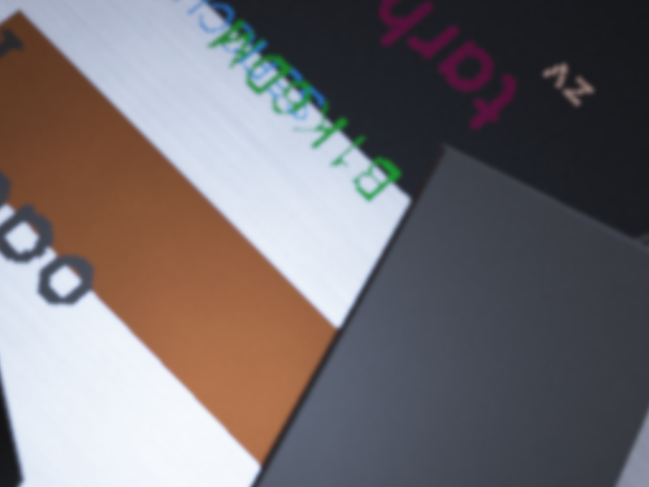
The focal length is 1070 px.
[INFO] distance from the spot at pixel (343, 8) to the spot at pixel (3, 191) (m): 0.08
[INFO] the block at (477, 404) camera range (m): 0.16
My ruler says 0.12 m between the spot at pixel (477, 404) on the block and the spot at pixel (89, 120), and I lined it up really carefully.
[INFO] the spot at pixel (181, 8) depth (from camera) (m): 0.25
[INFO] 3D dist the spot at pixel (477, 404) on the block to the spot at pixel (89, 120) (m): 0.12
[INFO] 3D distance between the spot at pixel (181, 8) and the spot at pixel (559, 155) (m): 0.09
